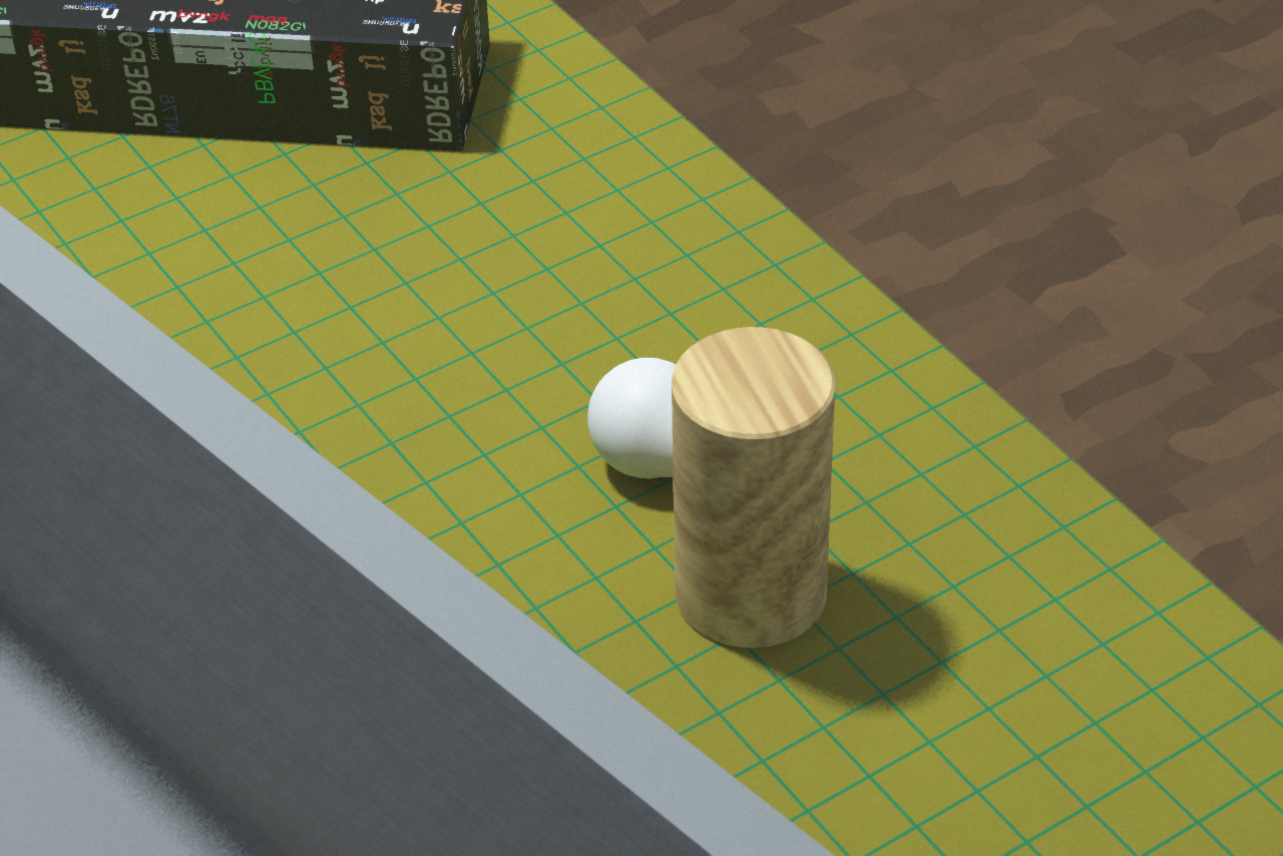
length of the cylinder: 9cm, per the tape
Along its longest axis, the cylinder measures 9cm.
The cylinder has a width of 4cm.
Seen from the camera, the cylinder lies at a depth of 70cm.
